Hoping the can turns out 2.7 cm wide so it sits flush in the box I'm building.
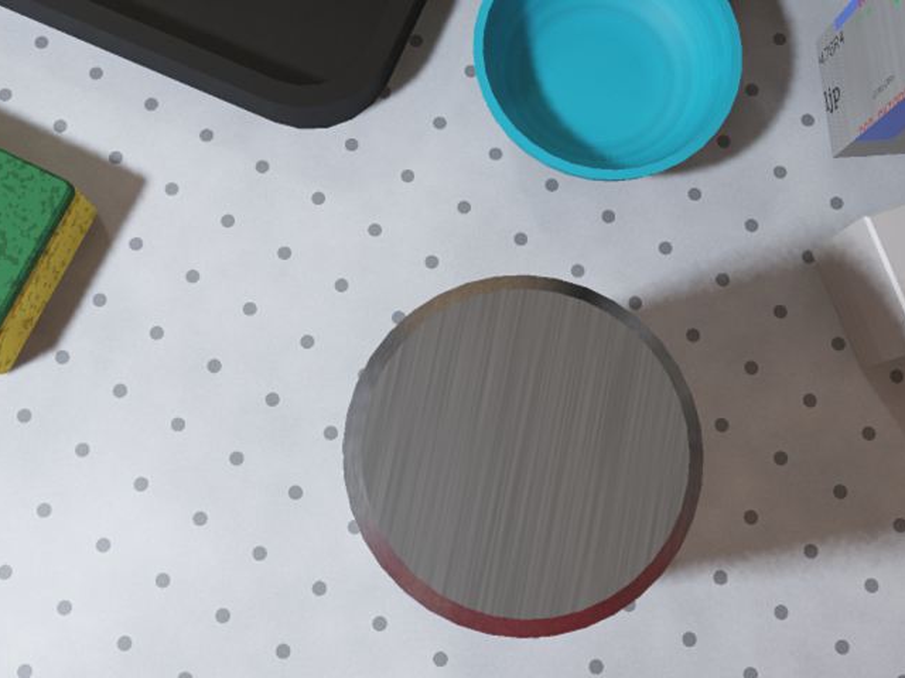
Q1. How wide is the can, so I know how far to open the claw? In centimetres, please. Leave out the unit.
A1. 7.3

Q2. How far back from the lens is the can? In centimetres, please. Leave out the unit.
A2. 20.7

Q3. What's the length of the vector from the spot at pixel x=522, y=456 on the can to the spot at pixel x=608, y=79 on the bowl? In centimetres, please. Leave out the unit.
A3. 17.1

